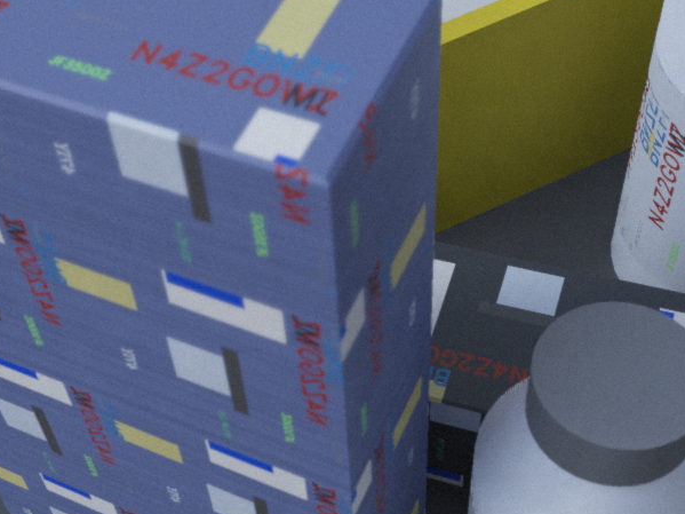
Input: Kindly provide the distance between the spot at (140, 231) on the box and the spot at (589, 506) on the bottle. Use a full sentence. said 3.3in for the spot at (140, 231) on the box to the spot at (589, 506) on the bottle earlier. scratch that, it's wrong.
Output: In the real scene, the spot at (140, 231) on the box and the spot at (589, 506) on the bottle are separated by 3.8in, point to point.
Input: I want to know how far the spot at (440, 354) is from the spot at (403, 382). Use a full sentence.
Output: Going straight from the spot at (440, 354) to the spot at (403, 382) covers 3in.
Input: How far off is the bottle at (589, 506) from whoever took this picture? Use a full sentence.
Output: The camera is separated from the bottle at (589, 506) by 8.7in.
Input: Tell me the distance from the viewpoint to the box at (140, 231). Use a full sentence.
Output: Relative to the camera, the box at (140, 231) sits at a depth of 7in.
